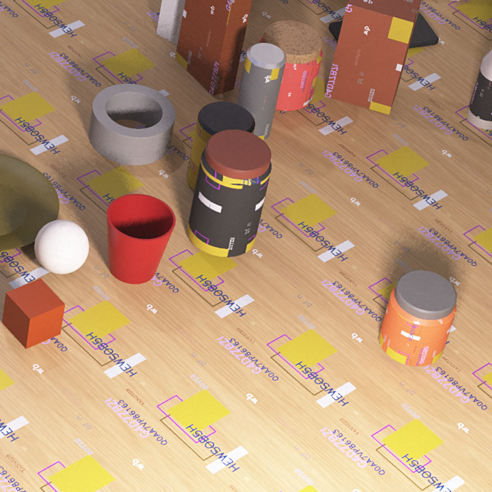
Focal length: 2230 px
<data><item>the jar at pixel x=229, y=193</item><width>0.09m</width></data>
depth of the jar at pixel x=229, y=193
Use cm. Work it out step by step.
True span ≈ 9.0 cm (given)
Edges: (195, 185), (263, 201)
Span in pixels = √((263 − 195)² + (201 − 185)²) = 70 px
Depth = focal length × true span / span in pixels = 2230 × 9.0 / 70 = 286.7 cm
